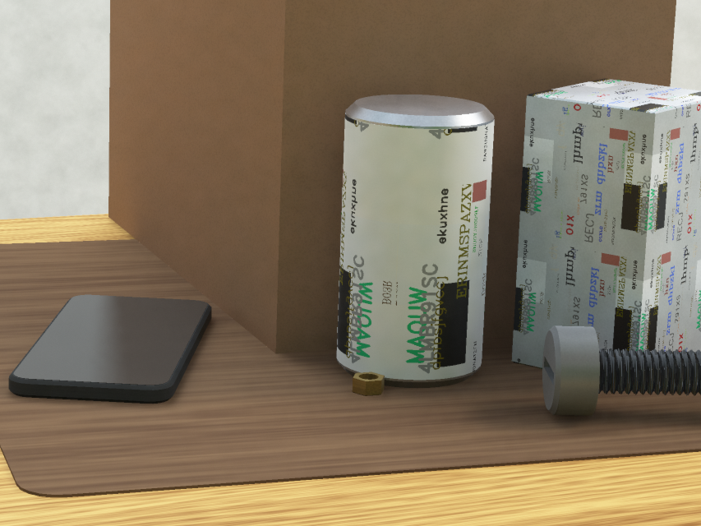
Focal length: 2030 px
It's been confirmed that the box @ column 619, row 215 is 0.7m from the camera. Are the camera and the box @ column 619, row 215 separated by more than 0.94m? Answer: Nope
